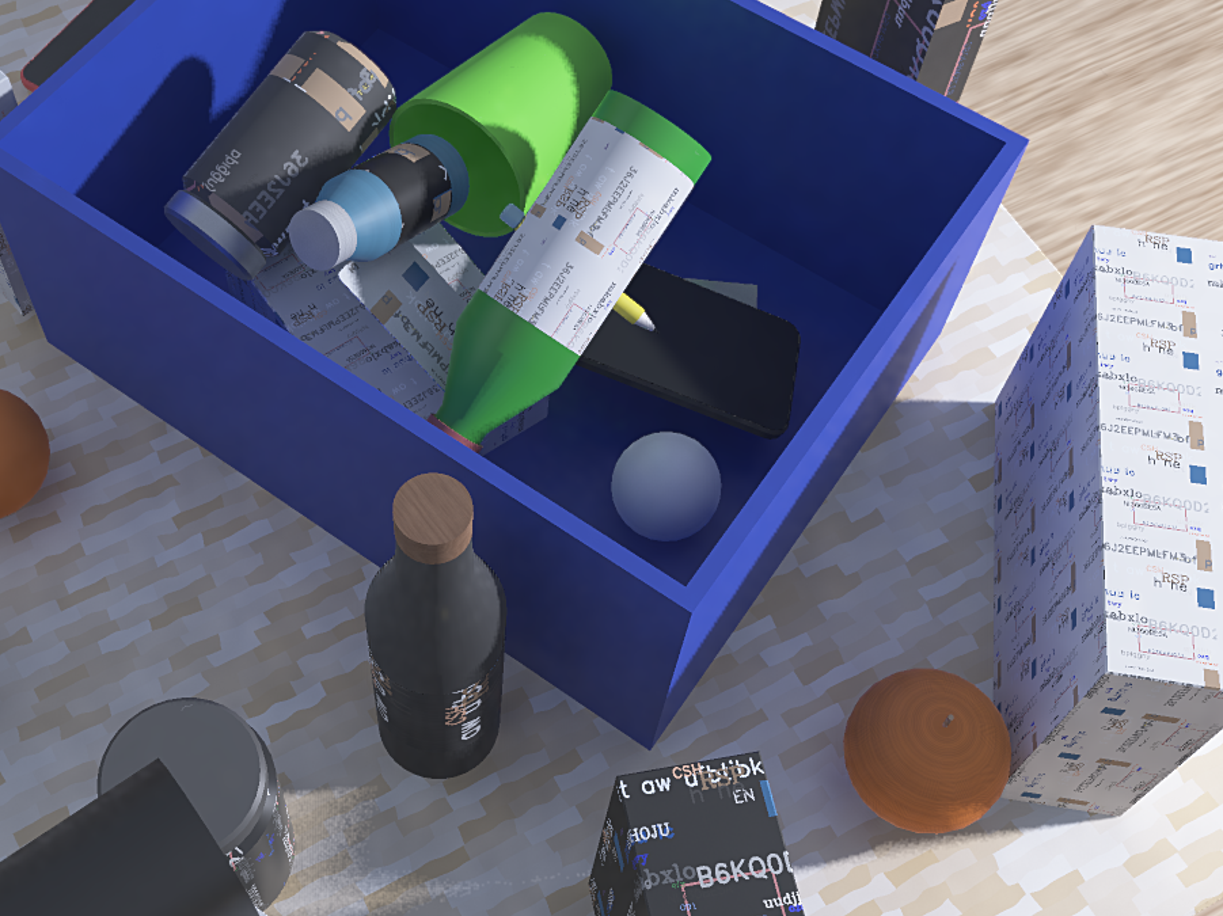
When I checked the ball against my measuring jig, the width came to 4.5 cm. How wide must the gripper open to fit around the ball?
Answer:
4.5 cm
